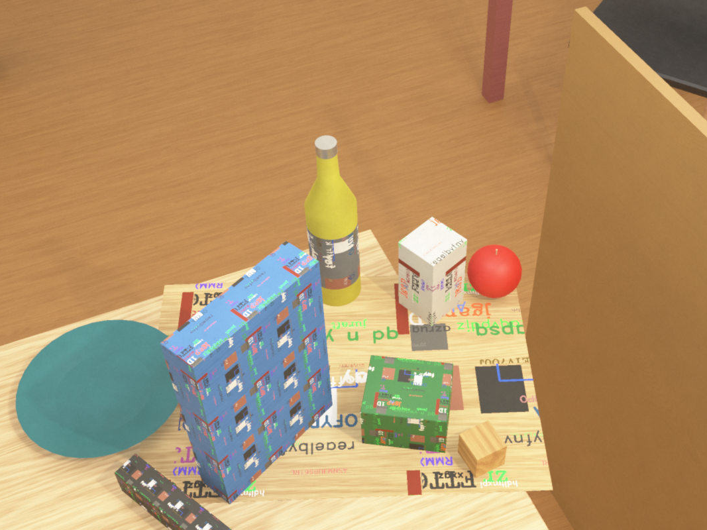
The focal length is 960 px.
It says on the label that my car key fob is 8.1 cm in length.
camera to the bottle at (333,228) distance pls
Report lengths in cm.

137.5 cm

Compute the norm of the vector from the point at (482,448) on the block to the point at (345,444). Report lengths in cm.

19.2 cm

